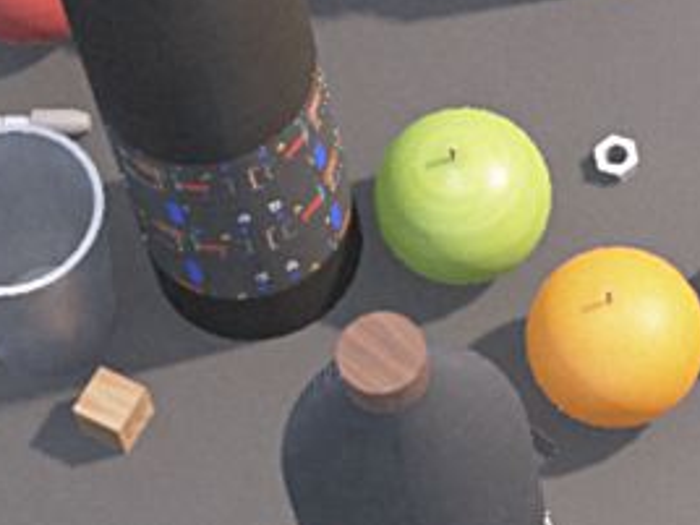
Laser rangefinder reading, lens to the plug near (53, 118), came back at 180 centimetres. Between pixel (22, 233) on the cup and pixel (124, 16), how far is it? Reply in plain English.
Taking depth into account, pixel (22, 233) on the cup and pixel (124, 16) are 22 centimetres apart.
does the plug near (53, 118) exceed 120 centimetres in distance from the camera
Yes.
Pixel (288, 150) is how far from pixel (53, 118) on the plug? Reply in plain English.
Straight-line distance, pixel (53, 118) on the plug to pixel (288, 150): 19 centimetres.
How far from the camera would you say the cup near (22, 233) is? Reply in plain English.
The cup near (22, 233) sits 176 centimetres from the camera.
